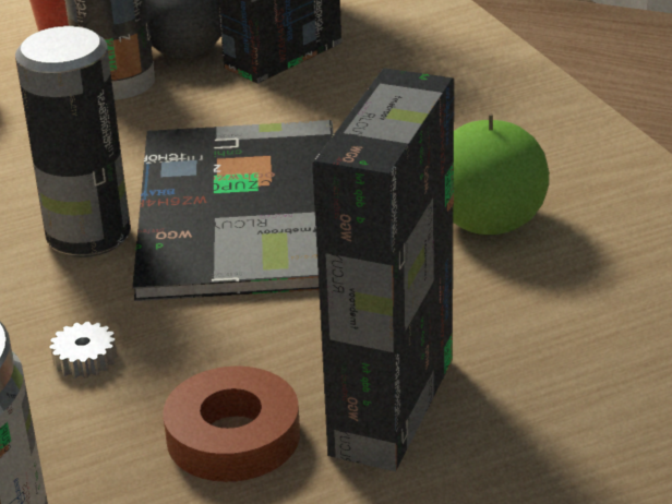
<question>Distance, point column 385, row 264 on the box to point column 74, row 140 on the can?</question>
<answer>Around 268 mm.</answer>
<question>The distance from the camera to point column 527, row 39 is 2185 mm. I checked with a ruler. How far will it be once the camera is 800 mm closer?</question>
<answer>It works out to 1385 mm.</answer>
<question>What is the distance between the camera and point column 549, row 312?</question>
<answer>That's 903 mm.</answer>
